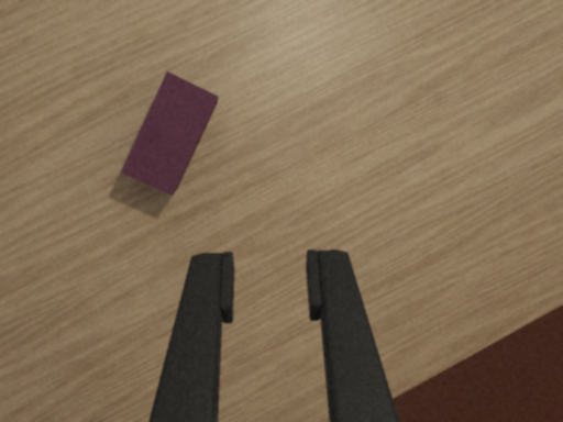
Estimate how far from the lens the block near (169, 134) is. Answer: 39.1 cm from the camera.
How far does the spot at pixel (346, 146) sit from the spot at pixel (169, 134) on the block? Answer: About 16.4 cm, straight-line.
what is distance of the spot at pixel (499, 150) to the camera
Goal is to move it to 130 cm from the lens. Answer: Roughly 49.1 cm.
